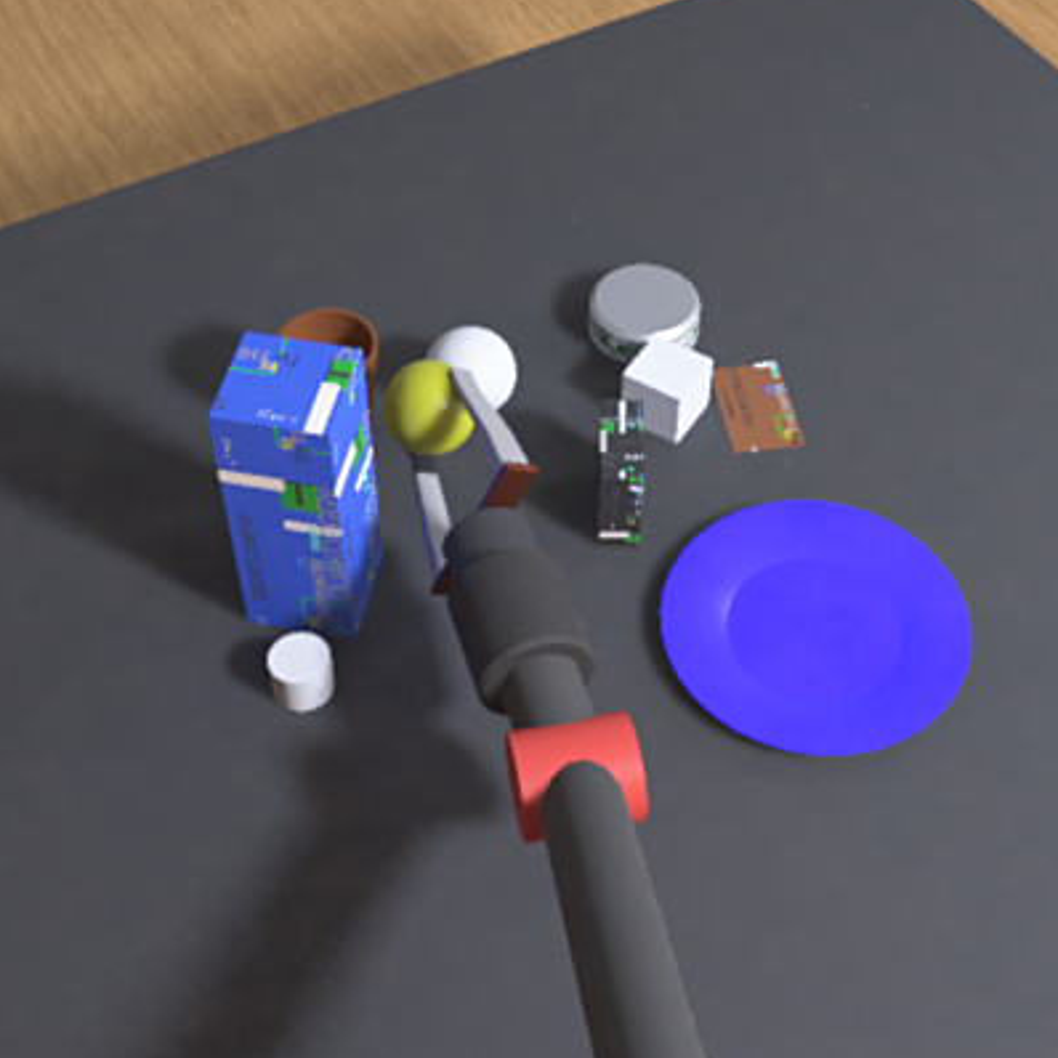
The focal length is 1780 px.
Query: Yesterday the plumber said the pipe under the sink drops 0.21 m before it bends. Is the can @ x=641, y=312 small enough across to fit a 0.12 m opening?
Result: yes
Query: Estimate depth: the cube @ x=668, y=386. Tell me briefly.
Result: 1.29 m, roughly.
